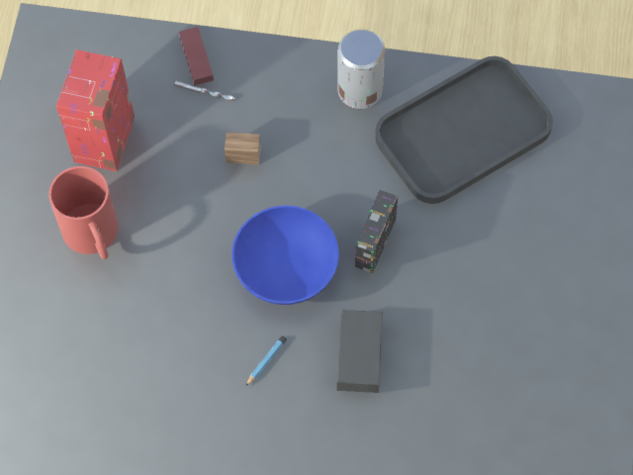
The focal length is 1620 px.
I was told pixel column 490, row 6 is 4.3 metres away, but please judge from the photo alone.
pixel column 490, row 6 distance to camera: 3.41 metres.
